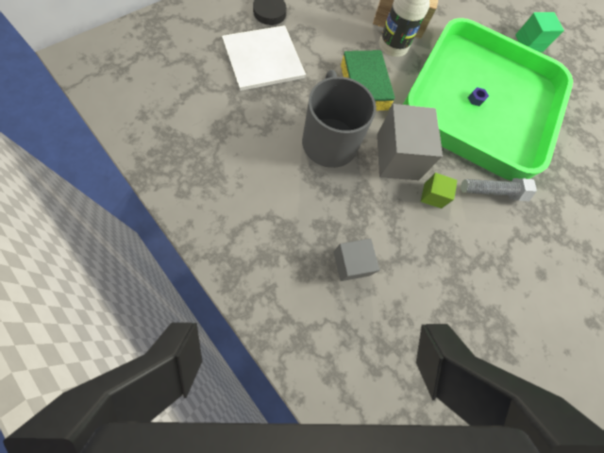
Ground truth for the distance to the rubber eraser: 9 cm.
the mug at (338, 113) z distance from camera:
45.7 cm
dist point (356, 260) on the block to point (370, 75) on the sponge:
29.9 cm
